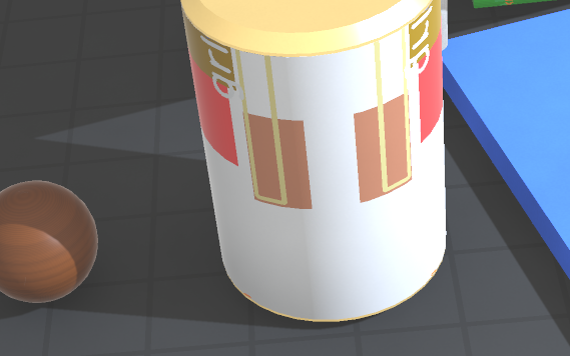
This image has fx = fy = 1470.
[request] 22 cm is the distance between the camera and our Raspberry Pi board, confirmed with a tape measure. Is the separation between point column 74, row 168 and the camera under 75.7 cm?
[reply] Yep.
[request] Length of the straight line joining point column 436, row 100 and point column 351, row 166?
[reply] The distance is about 3.4 cm.
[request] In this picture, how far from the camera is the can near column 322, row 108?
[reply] Approximately 40.6 cm.
